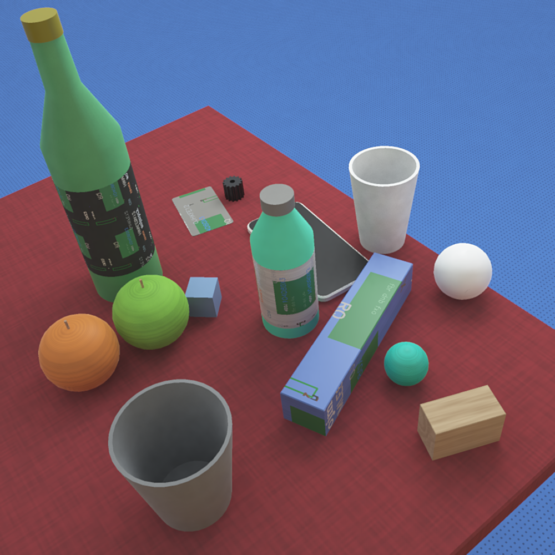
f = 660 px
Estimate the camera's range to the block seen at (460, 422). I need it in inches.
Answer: 20.8 inches.
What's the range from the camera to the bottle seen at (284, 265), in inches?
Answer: 23.3 inches.
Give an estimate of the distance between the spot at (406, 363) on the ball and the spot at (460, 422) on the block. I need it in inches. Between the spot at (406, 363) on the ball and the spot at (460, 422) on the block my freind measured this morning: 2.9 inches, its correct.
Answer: 2.9 inches.
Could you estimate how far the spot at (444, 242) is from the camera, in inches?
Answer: 65.7 inches.
